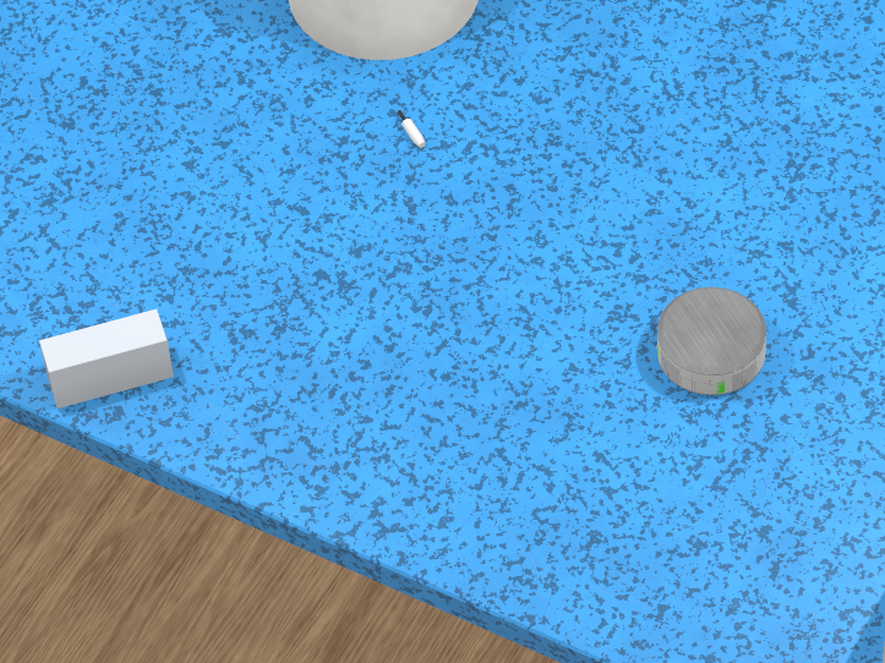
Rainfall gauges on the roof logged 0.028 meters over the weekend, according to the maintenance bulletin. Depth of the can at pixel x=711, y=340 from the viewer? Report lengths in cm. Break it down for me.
True size ~ 8.3 cm
Opposite edges: (657, 341), (765, 341)
Apparent size = 765 - 657 = 108 px
Focal length ~ 3380 px
Distance from the camera = focal length * true size / apparent size = 3380 * 8.3 / 108 = 259.8 cm
